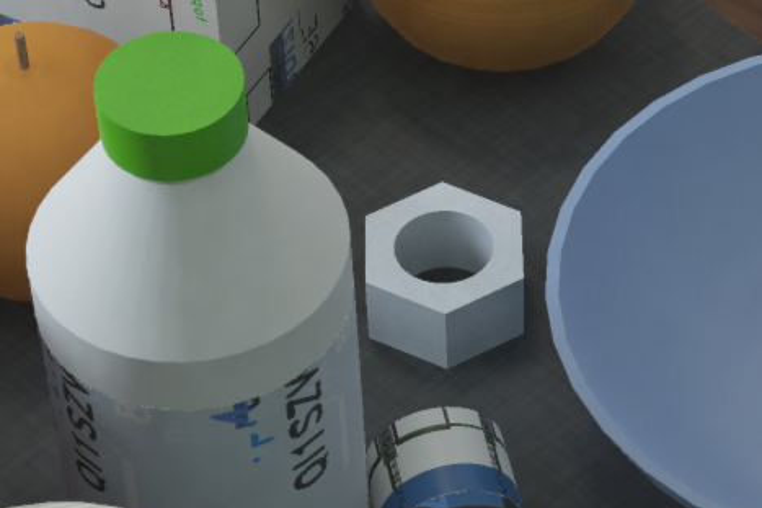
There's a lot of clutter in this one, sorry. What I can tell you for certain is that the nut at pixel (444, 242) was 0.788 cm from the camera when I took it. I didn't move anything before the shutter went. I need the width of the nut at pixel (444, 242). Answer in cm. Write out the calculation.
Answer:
0.788 cm can't be right, so I'll go by the picture.
Distance ≈ 78.8 cm
Endpoints: (366, 276), (522, 276)
Apparent size = 522 - 366 = 156 px
Focal length ≈ 3240 px
Actual size = distance × apparent size / focal length = 78.8 × 156 / 3240 = 3.8 cm
